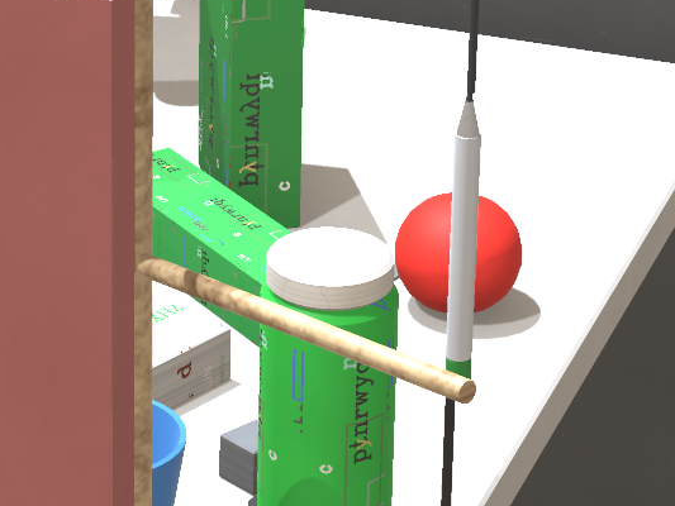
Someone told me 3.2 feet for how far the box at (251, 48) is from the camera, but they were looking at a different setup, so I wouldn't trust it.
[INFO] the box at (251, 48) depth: 6.7 feet
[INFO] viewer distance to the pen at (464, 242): 5.1 feet
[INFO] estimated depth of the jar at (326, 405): 5.7 feet
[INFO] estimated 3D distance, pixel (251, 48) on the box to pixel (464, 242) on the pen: 1.7 feet
